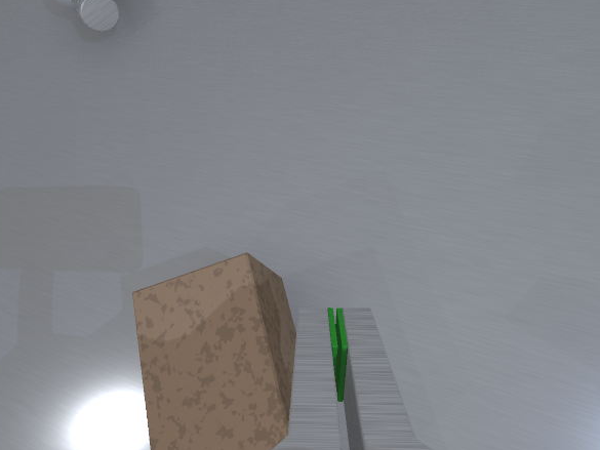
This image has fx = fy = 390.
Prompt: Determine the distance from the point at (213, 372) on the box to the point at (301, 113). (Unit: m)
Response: 0.155

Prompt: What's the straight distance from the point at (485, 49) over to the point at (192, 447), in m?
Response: 0.238

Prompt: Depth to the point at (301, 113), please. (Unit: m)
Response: 0.231

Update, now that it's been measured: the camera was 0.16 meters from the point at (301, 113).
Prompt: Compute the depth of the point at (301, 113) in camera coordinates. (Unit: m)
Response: 0.16

